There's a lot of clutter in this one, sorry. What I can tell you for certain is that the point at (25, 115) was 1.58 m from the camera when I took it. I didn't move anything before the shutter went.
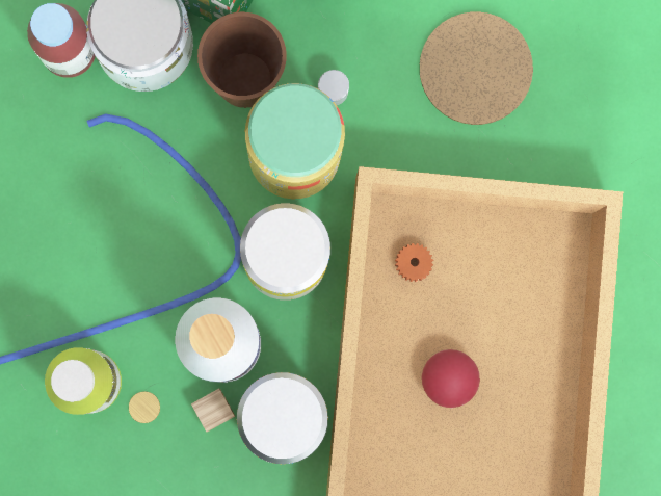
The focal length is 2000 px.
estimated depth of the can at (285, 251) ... 1.45 m
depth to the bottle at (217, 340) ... 1.34 m
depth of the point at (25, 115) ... 1.58 m
